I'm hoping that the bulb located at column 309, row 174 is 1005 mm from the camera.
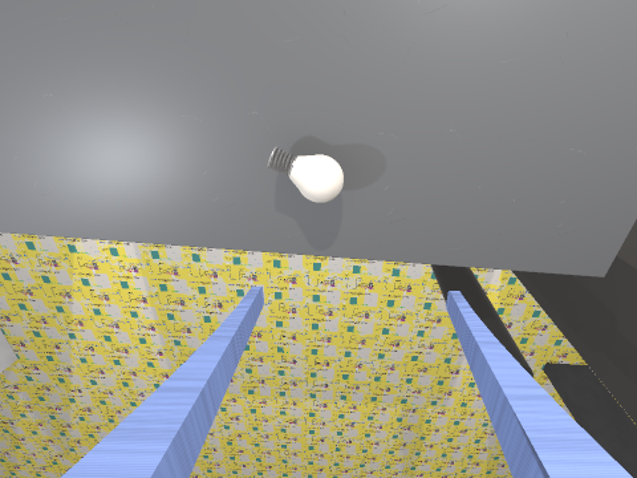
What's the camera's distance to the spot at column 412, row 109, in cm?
33 cm
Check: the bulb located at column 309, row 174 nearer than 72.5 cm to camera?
Yes
